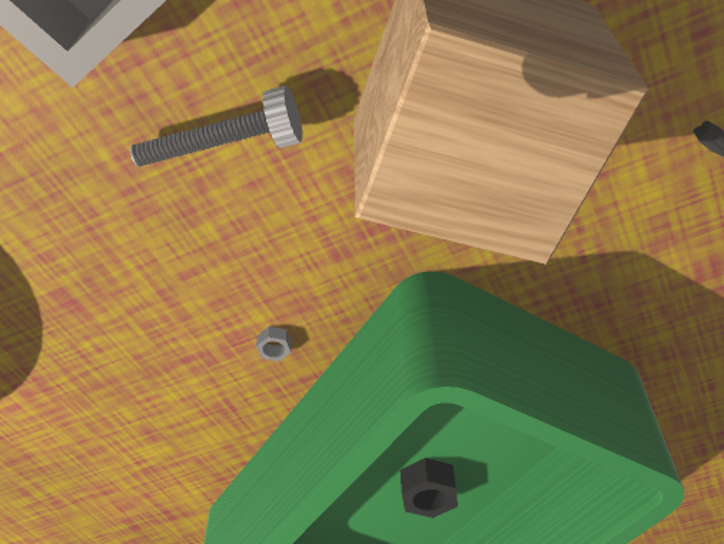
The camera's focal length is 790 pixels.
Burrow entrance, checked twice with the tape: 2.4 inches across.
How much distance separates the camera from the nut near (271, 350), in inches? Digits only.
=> 9.9
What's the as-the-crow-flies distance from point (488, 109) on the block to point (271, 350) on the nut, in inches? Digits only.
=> 5
